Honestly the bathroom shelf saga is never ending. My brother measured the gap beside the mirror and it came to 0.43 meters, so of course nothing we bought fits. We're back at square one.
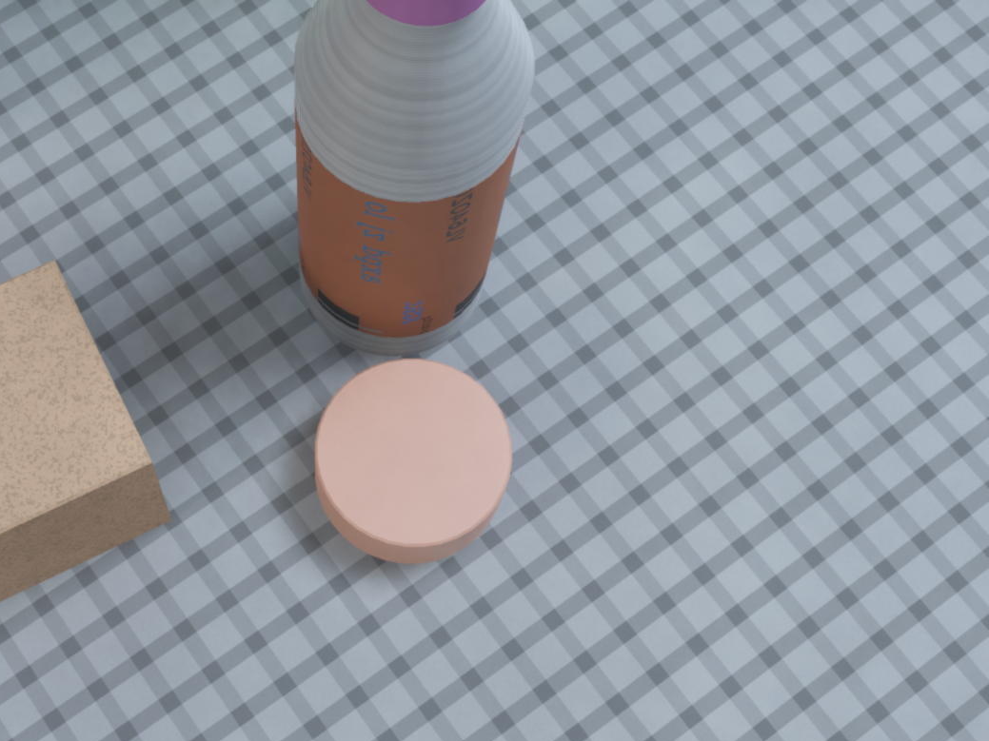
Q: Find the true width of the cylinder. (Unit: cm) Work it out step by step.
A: Depth ≈ 42.0 cm
Endpoints: (315, 461), (511, 461)
Apparent span = 511 - 315 = 196 px
Focal length ≈ 1580 px
True span = depth * apparent span / focal length = 42.0 * 196 / 1580 = 5.2 cm
